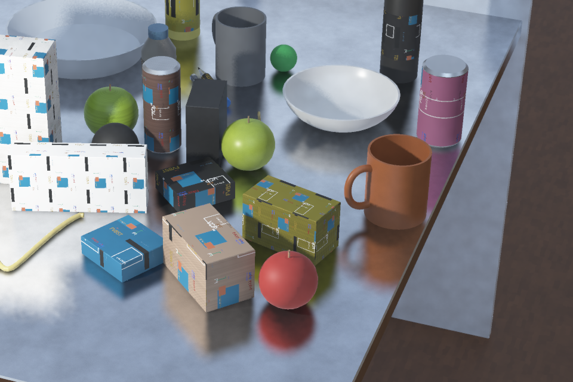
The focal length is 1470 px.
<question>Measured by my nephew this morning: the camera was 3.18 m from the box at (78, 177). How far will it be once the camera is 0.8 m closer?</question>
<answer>2.38 m.</answer>
